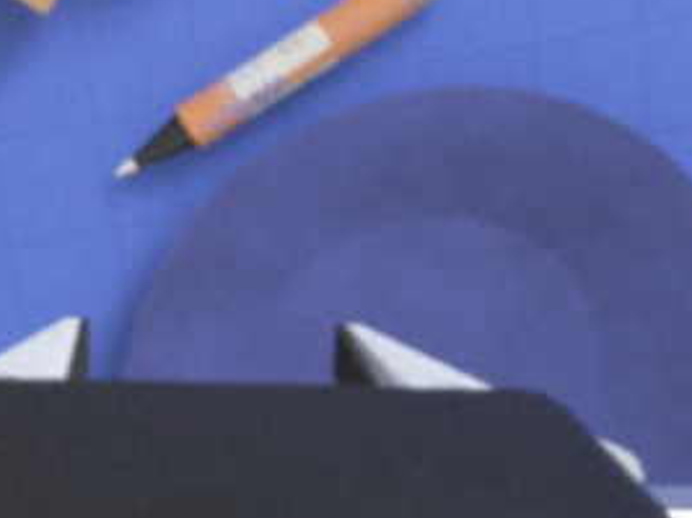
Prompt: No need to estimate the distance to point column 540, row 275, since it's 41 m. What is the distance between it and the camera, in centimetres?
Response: 41 m can't be right. It looks like about 41 centimeters.

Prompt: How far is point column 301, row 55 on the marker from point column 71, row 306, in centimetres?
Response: 14 centimeters.

